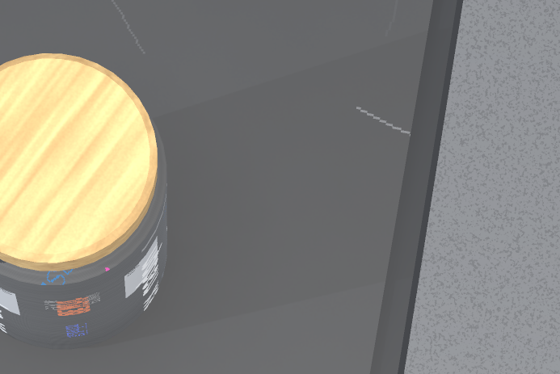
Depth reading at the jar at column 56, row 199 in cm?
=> about 86.7 cm
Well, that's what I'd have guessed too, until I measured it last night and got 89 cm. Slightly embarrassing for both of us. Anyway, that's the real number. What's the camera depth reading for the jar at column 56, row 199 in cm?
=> 89 cm
